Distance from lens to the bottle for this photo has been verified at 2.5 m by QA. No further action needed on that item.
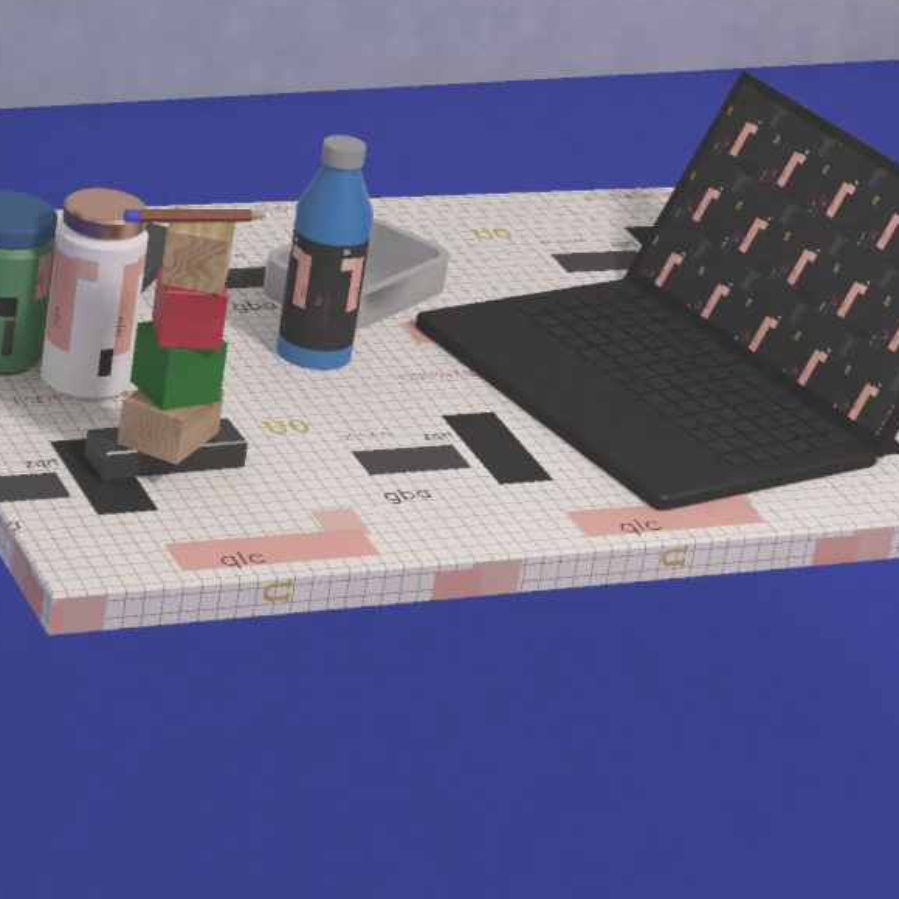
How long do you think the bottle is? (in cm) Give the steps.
Distance ≈ 250.0 cm, as given
Edge pixels: (311, 367), (346, 137)
Size in the image = √((346 - 311)² + (367 - 137)²) = 233 px
Focal length ≈ 3610 px
True size = distance · size in the image / focal length = 250.0 · 233 / 3610 = 16.1 cm
